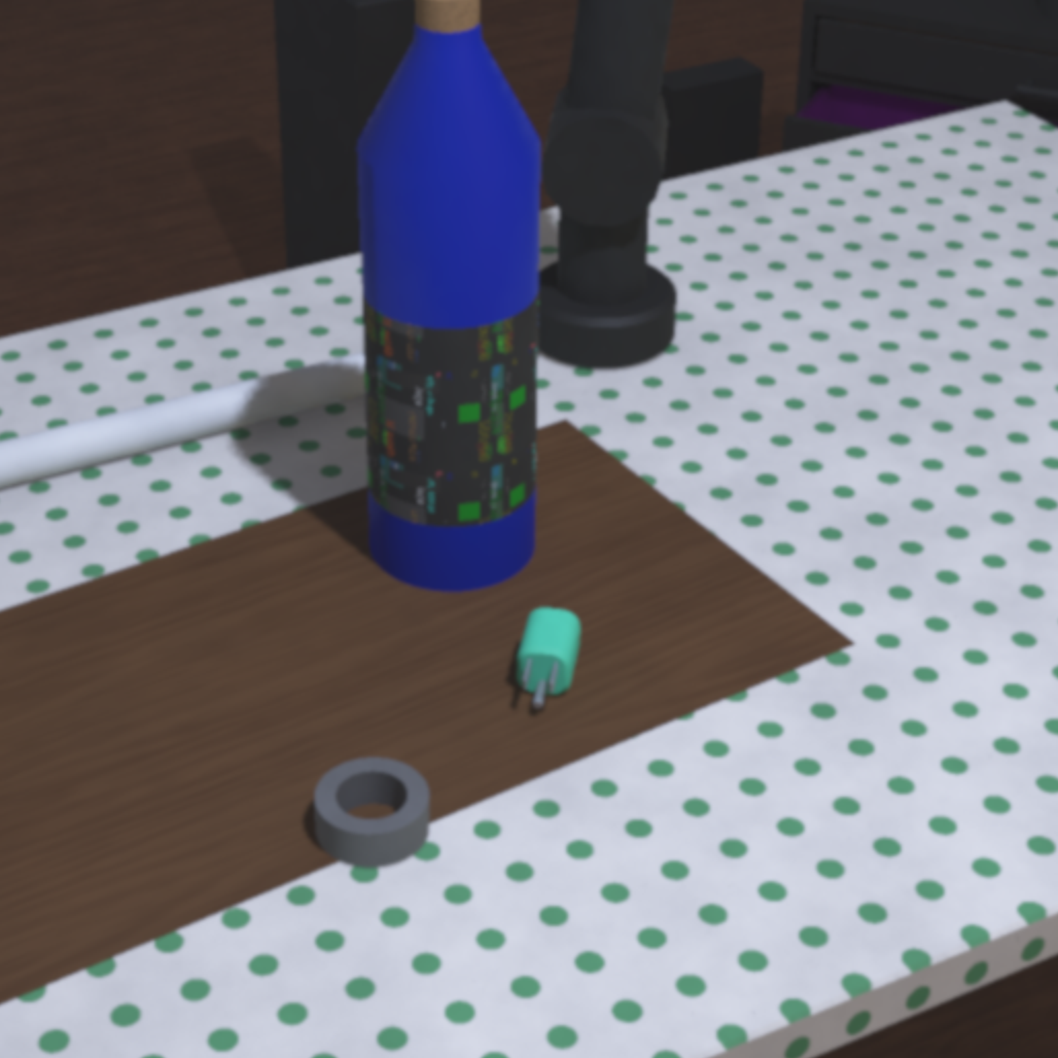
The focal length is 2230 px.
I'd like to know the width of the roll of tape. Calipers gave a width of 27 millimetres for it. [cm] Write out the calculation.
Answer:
True span ≈ 2.7 cm (given)
Answer: 2.7 cm
